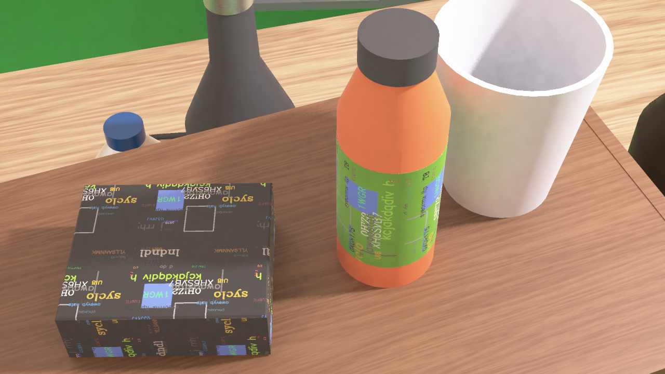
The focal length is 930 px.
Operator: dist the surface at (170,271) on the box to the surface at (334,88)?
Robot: approximately 0.557m
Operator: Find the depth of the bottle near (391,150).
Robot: approximately 0.353m
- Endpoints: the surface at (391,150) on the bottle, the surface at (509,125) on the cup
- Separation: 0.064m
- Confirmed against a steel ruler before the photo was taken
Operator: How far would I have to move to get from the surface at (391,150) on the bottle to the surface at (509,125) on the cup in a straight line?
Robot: 0.064m
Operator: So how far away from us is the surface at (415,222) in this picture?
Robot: approximately 0.389m
